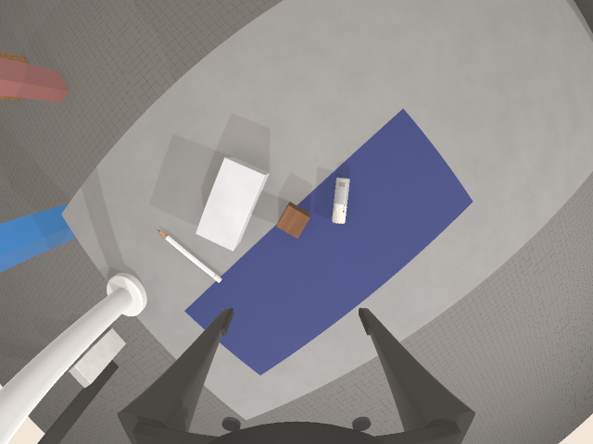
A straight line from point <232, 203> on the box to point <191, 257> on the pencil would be 14.3cm long.
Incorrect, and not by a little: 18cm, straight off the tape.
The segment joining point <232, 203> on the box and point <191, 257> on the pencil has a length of 18cm.
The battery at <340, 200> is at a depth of 55.7cm.
